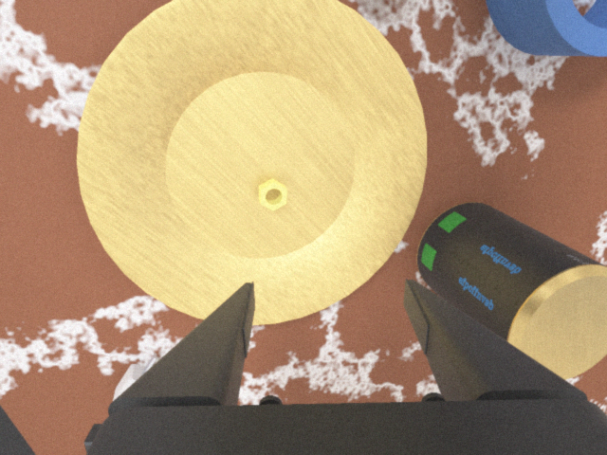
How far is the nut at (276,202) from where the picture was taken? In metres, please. 0.27
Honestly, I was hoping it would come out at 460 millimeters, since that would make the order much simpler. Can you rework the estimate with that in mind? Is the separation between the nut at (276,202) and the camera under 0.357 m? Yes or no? Yes.
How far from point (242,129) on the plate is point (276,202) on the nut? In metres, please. 0.049
